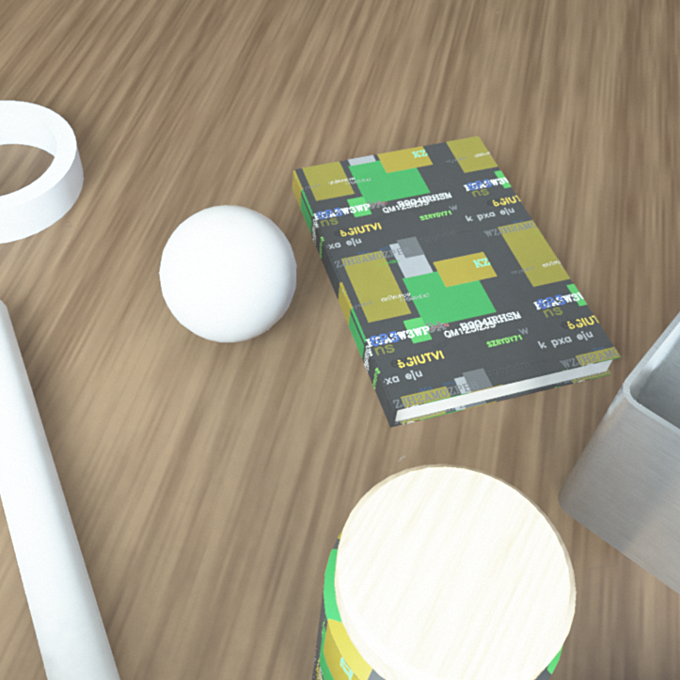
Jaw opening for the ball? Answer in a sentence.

I'd say 6.4 centimeters.

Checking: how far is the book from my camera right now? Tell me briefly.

Depth: 43.3 centimeters.

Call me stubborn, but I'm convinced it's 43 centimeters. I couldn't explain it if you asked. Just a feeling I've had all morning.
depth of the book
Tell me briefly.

Estimated at 43.3 centimeters.

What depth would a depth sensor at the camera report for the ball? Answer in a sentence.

Its depth is about 37.7 centimeters.

